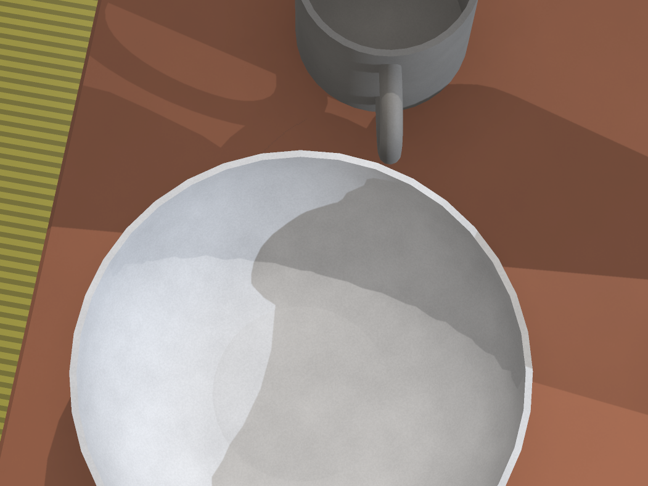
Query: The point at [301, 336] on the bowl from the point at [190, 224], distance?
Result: Approximately 7.1 cm.
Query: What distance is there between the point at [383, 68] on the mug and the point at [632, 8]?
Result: Approximately 14.7 cm.
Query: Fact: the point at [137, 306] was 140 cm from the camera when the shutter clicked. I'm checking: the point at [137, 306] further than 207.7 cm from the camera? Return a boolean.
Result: false
